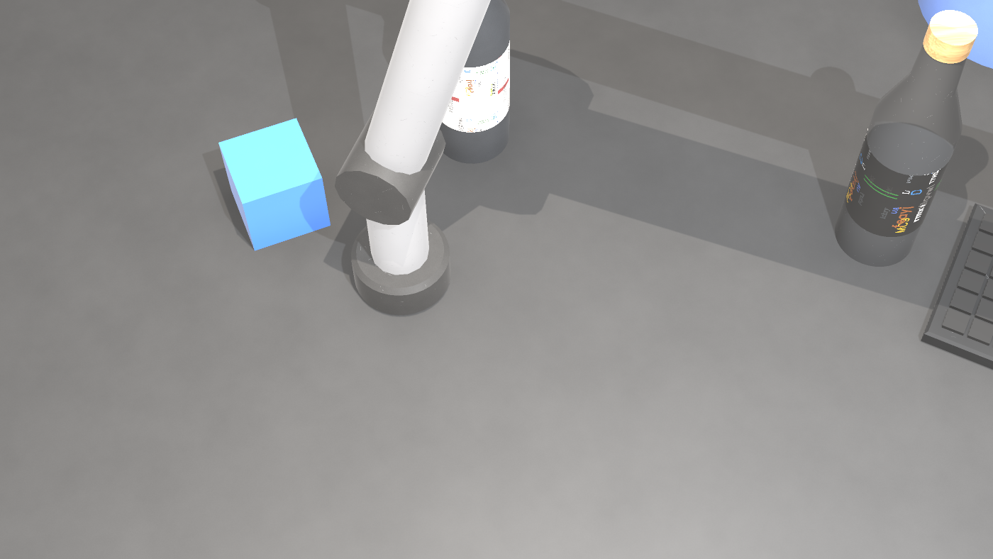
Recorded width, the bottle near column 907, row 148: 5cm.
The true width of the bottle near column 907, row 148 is 5cm.
